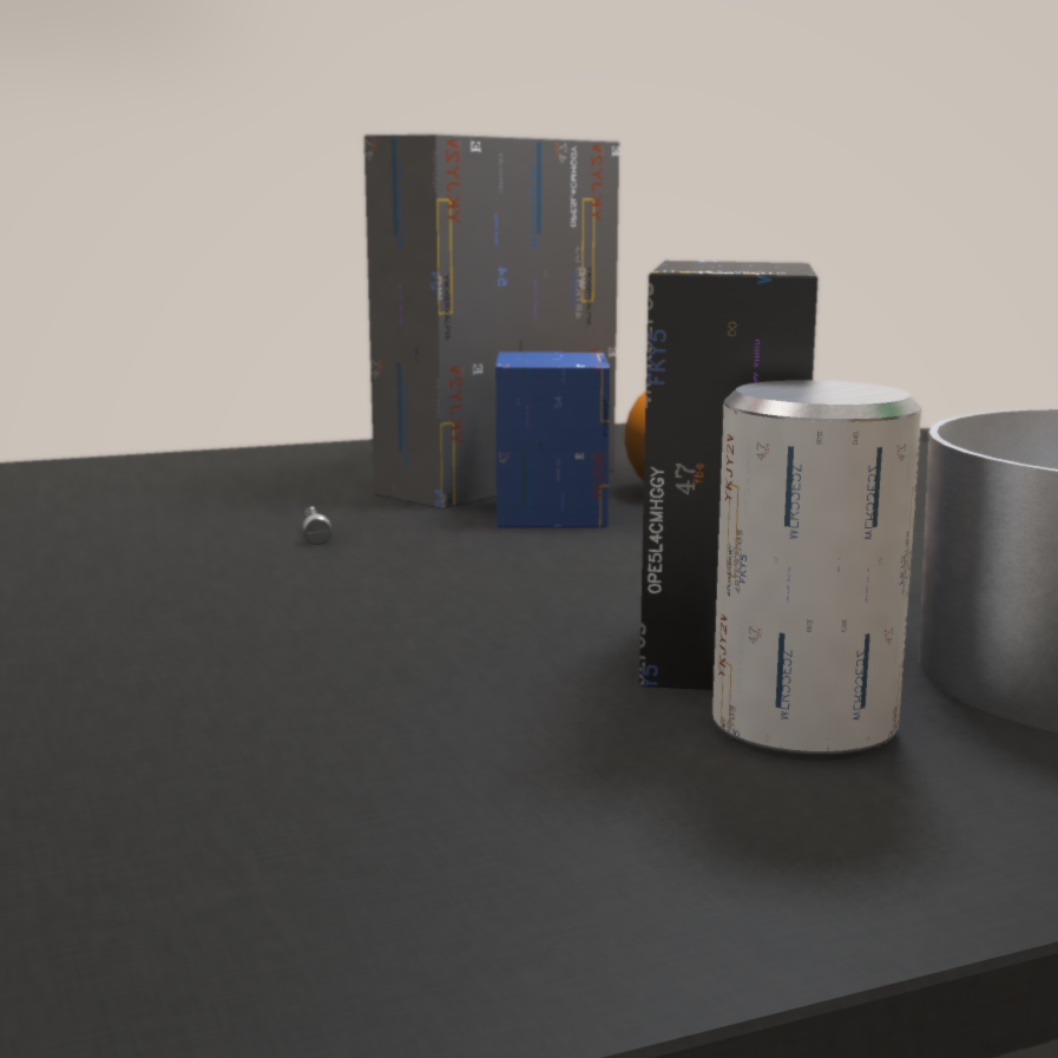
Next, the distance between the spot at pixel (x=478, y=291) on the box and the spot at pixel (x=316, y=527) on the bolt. About 18.2 cm apart.
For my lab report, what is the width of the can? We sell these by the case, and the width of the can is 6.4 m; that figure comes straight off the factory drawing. About 6.4 cm, going by the photo. Is 6.4 m a typo?
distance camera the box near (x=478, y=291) Roughly 86.7 cm from the viewpoint.
